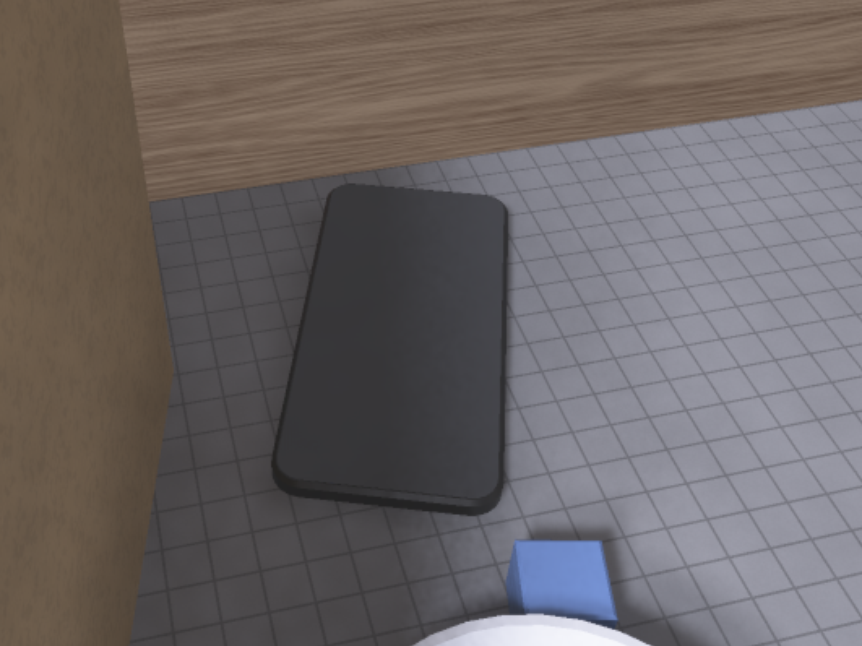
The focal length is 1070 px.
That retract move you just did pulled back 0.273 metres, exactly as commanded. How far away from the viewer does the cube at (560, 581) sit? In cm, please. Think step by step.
Actual size ≈ 2.8 cm
Endpoints: (507, 585), (609, 585)
Apparent size = 609 - 507 = 102 px
Distance = focal length · actual size / apparent size = 1070 · 2.8 / 102 = 29.4 cm
